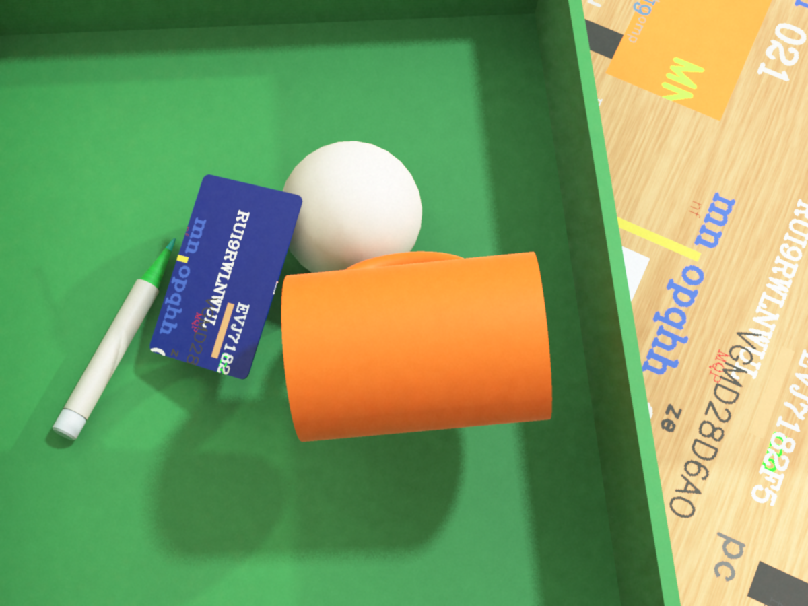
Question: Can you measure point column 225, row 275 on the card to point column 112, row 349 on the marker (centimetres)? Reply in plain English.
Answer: The distance is about 6.5 centimetres.

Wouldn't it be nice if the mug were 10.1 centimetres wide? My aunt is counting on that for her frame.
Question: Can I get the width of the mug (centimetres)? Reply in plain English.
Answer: 9.9 centimetres wide.

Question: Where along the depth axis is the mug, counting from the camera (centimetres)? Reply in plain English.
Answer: The camera is 45 centimetres from the mug.

